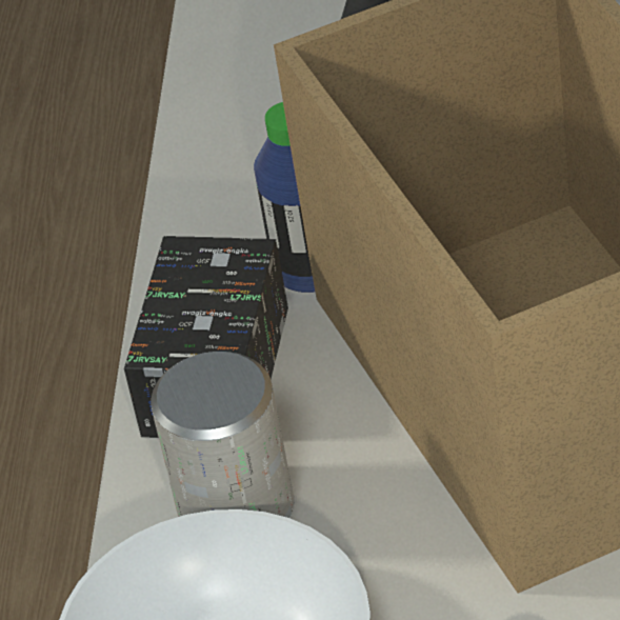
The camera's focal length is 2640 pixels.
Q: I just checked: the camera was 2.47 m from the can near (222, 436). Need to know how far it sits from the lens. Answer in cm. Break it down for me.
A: Depth ≈ 247.0 cm, as given
There's nothing to calculate: the depth is 247.0 cm.
